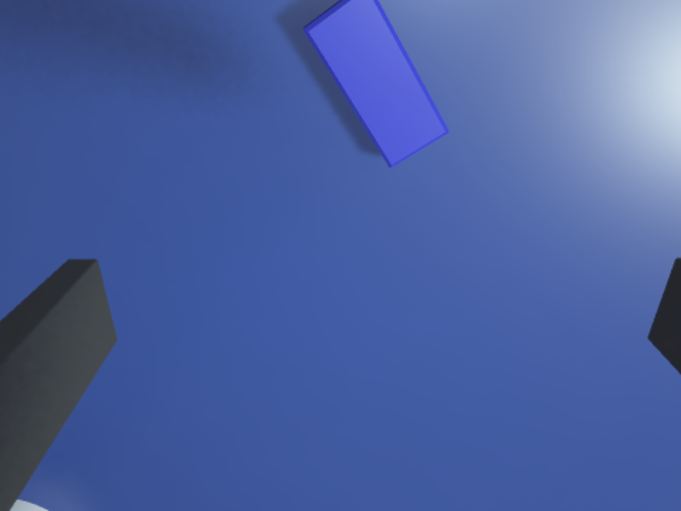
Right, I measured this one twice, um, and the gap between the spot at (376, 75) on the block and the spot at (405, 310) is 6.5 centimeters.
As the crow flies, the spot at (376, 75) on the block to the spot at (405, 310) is 6.5 centimeters.
